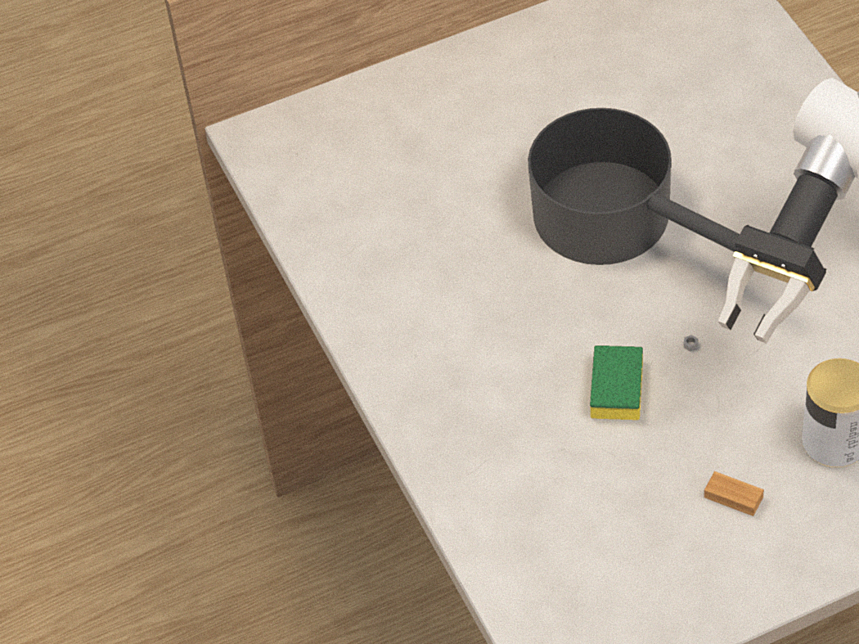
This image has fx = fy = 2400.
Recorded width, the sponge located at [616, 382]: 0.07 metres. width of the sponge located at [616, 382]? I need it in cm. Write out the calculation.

True size ≈ 7.0 cm, as given
There's nothing to calculate: the width is 7.0 cm.
